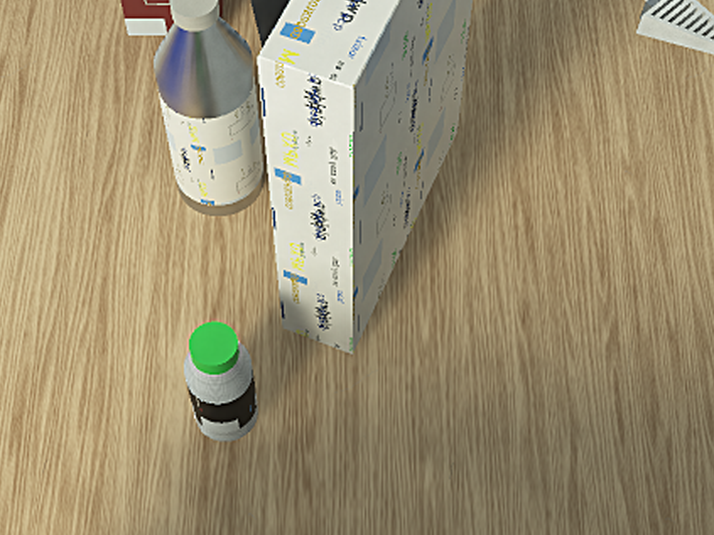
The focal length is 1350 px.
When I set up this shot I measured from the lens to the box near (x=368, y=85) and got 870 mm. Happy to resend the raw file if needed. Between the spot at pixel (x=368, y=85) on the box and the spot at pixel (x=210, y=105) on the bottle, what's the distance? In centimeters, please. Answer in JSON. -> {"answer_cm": 24.6}
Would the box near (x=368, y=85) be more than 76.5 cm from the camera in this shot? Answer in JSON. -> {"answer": true}
